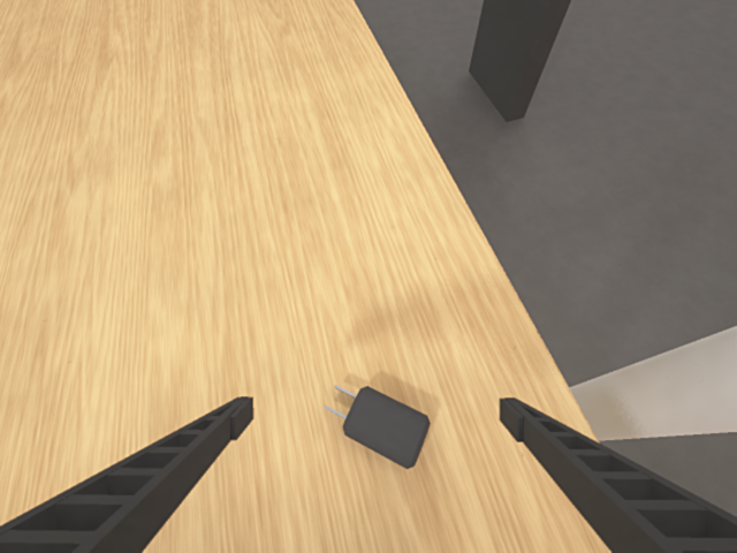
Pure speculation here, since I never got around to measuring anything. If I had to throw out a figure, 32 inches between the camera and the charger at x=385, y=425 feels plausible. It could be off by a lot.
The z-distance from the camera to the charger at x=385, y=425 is 7 inches.
